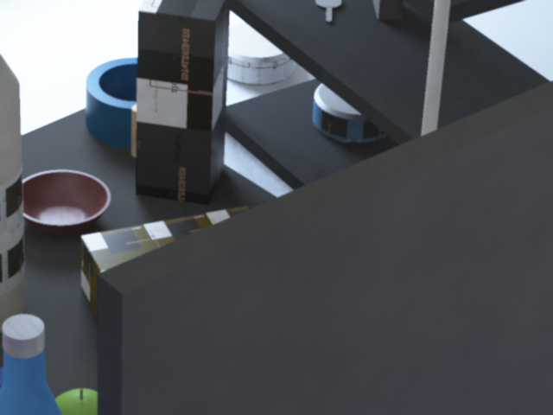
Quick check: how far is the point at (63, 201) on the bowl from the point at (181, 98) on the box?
~16 centimetres

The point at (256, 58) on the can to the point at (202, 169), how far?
~23.6 centimetres

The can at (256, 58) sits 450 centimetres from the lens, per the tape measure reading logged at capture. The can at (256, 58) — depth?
450 centimetres

